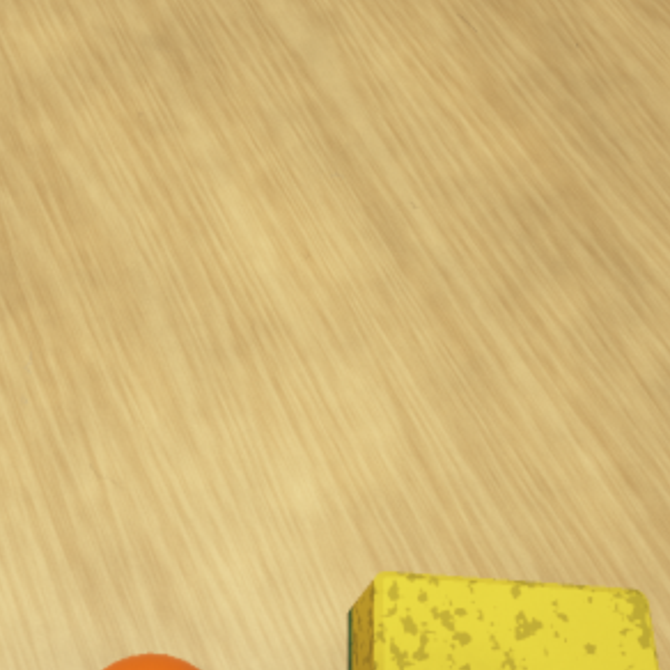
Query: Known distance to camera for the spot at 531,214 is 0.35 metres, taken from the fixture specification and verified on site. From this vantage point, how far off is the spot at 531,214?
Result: 0.35 metres.
